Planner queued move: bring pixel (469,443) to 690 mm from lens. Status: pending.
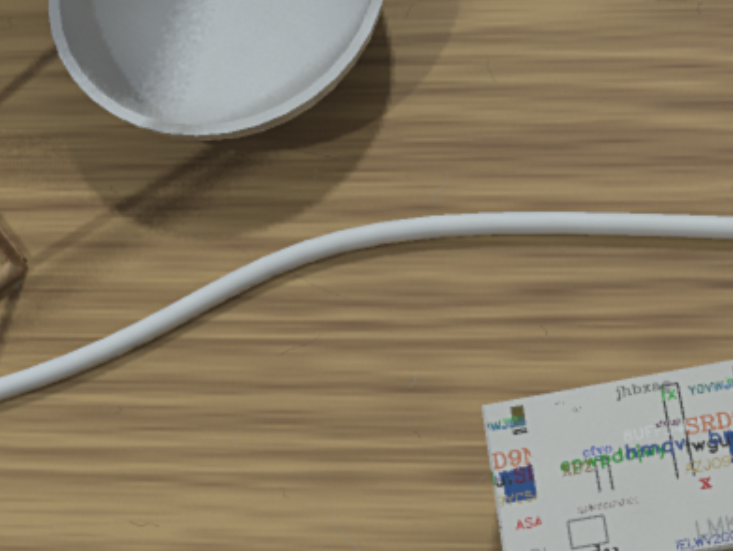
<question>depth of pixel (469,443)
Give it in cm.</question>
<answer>60.6 cm.</answer>
